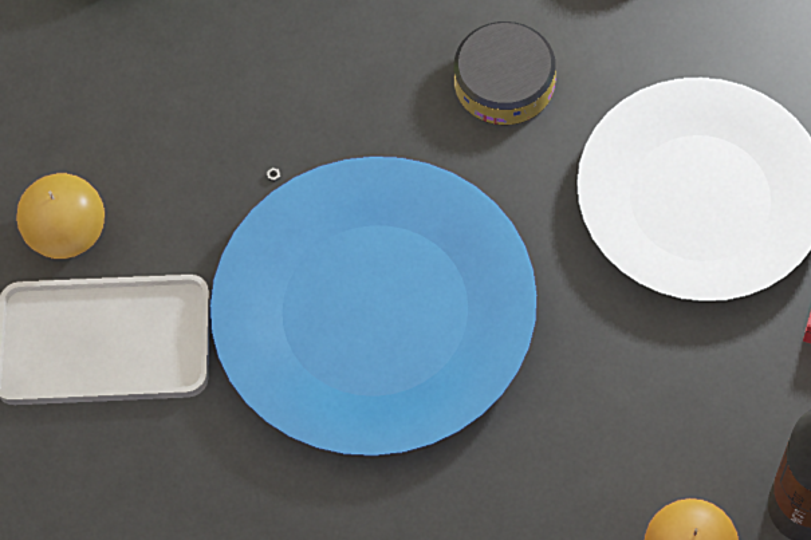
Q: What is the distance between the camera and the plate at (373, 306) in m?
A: 1.59 m.
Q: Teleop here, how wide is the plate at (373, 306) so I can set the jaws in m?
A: 0.26 m.
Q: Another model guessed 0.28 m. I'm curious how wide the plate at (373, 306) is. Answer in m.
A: 0.26 m.
